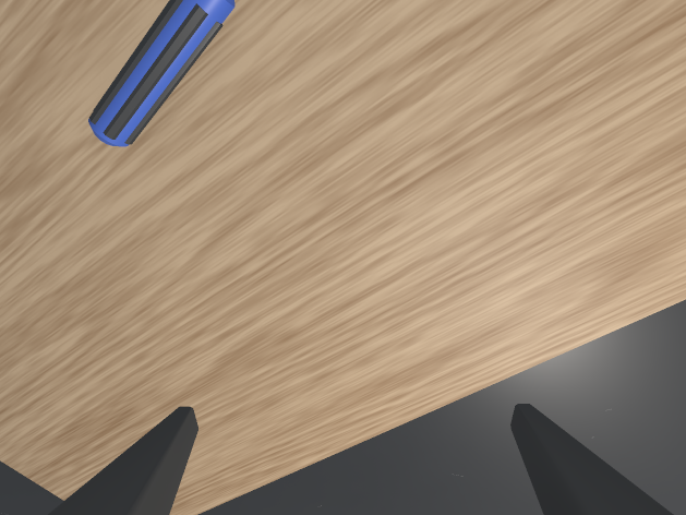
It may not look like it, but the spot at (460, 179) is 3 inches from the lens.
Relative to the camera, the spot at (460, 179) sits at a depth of 3 inches.
